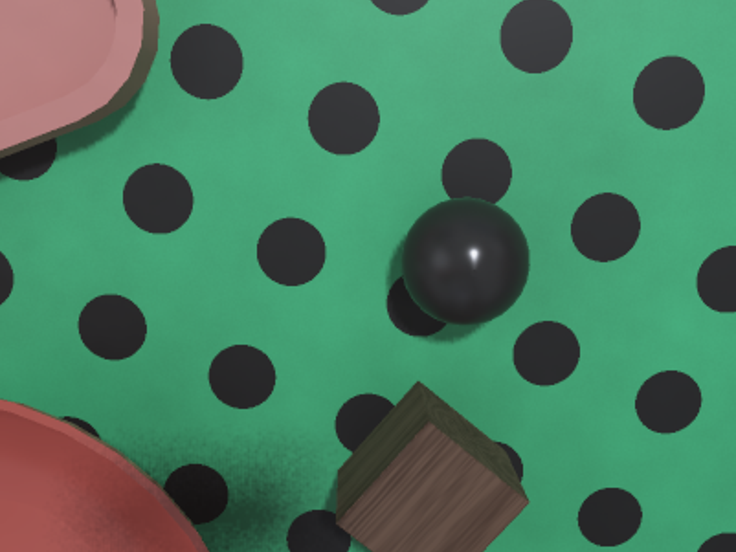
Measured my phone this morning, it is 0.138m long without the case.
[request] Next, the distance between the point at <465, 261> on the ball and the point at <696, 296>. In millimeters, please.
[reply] About 95 millimeters, straight-line.
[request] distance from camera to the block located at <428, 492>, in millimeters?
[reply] About 244 millimeters from the camera.
